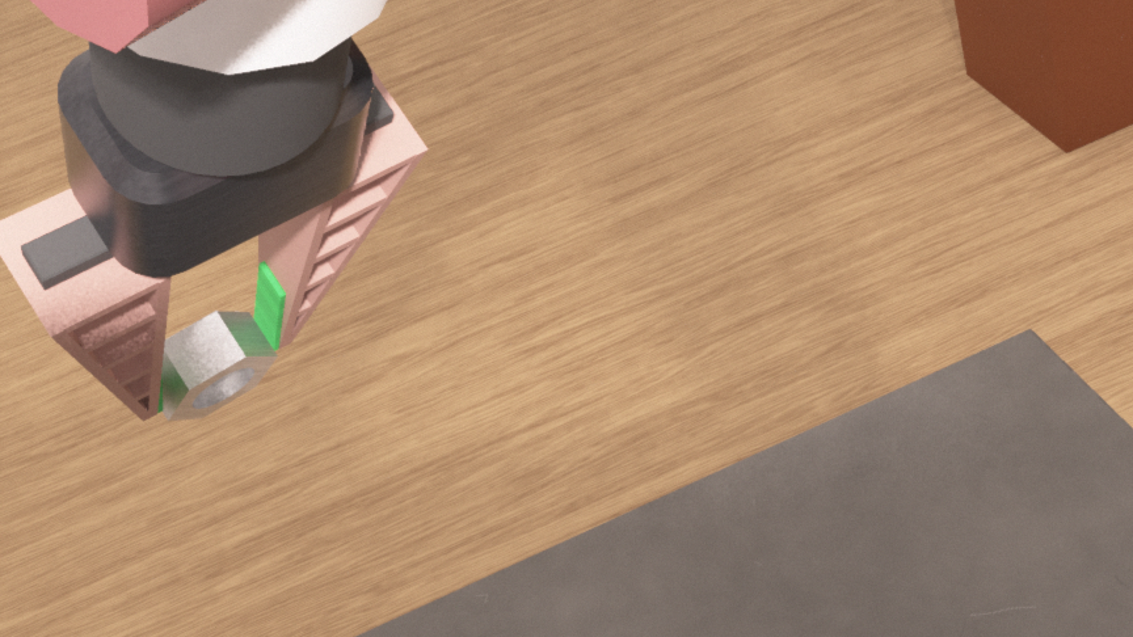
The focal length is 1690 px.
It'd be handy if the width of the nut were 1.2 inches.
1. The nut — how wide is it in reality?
1.3 inches.
